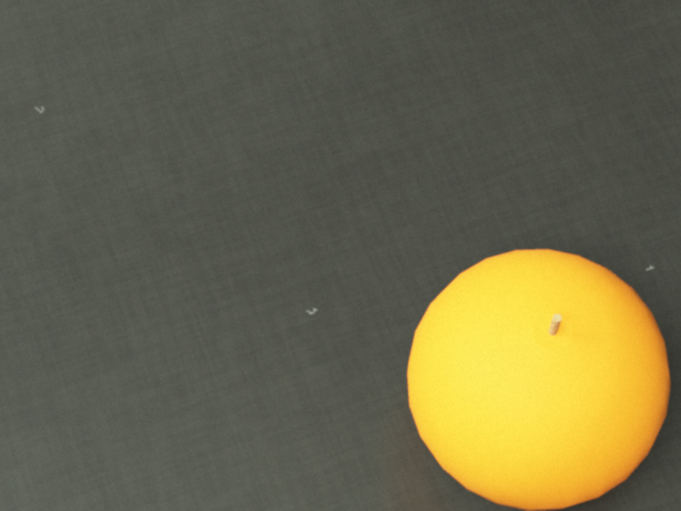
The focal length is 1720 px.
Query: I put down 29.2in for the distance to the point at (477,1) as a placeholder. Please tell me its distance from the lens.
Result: roughly 24.9in
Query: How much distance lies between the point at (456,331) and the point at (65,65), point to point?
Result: roughly 7.7in
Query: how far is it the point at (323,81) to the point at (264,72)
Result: roughly 0.8in
